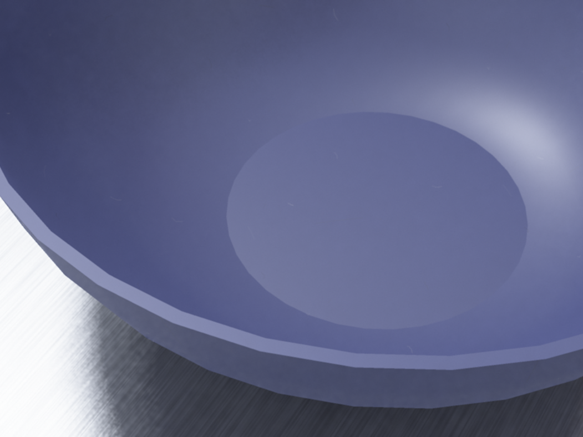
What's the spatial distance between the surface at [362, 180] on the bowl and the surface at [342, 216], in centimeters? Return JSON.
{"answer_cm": 1.5}
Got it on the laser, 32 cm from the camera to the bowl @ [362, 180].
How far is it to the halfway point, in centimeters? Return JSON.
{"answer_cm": 16}
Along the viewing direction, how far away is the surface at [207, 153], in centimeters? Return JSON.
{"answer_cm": 32.4}
